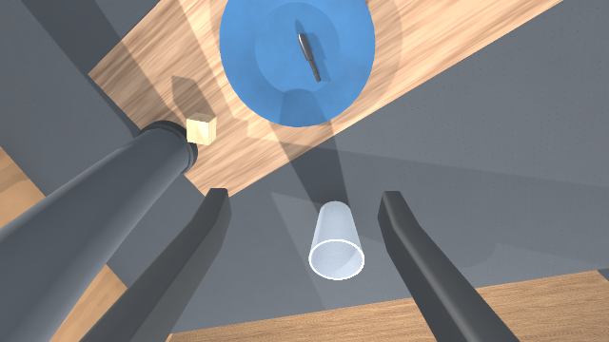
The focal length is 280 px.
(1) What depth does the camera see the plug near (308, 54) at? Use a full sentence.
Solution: The distance between the lens and the plug near (308, 54) is 35.8 centimeters.
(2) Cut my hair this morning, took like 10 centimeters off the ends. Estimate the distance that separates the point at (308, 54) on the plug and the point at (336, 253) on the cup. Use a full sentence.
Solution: Going straight from the point at (308, 54) on the plug to the point at (336, 253) on the cup covers 29.8 centimeters.
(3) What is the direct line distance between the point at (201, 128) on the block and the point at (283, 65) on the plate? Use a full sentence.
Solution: The direct distance between the point at (201, 128) on the block and the point at (283, 65) on the plate works out to 14.5 centimeters.
